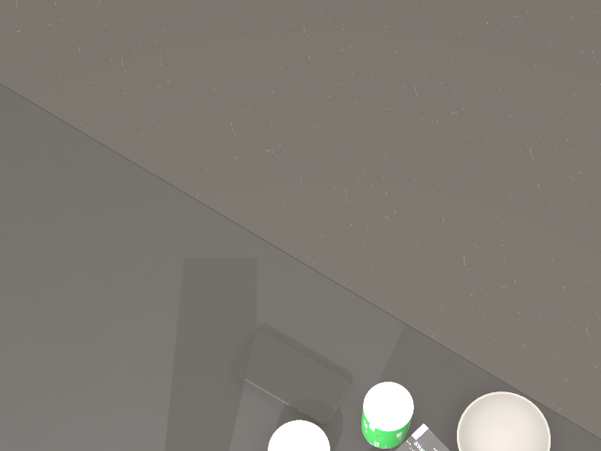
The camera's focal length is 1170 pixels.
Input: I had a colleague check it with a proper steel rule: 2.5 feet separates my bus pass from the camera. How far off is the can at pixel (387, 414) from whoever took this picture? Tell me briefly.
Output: 5 feet or so.
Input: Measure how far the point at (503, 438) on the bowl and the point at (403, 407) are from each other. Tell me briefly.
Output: Straight line: 0.6 feet.
